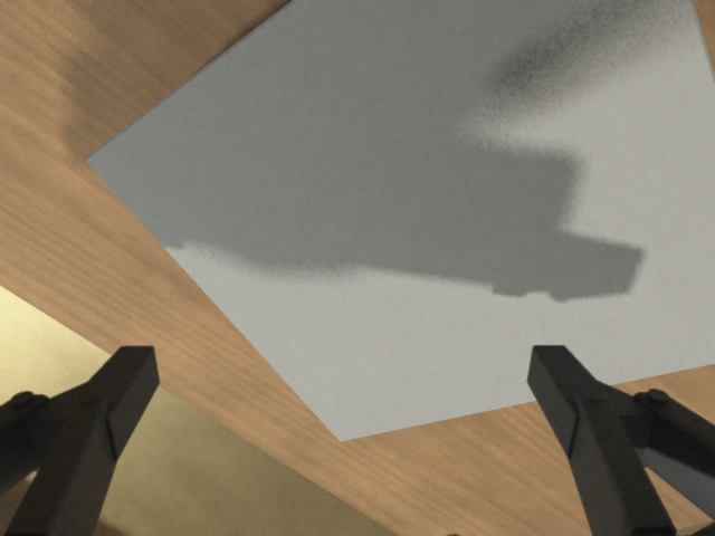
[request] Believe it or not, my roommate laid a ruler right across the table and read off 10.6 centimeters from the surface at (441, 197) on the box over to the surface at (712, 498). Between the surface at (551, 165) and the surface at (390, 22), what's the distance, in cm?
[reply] around 6.3 centimeters
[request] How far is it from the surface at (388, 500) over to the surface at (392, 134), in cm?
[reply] around 30.5 centimeters
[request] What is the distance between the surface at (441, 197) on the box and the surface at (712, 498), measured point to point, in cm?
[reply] 10.6 centimeters
